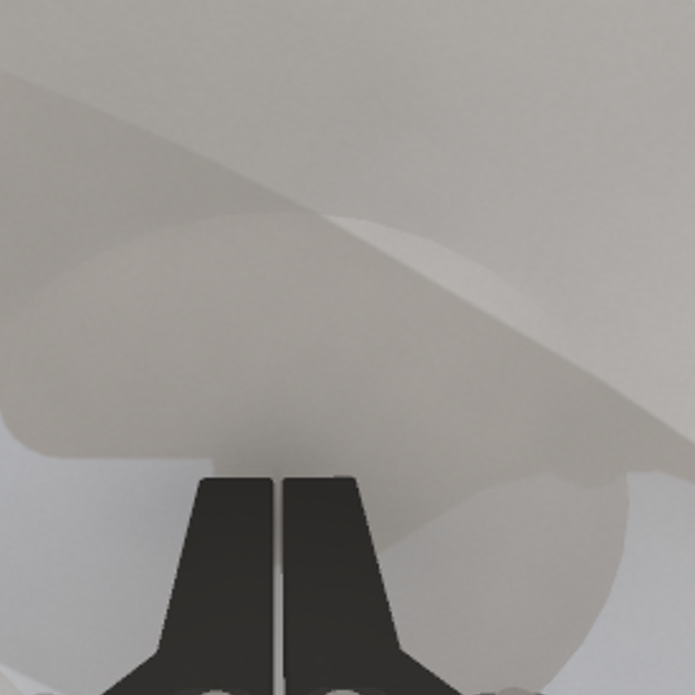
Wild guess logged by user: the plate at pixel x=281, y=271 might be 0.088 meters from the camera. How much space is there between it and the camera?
0.109 meters
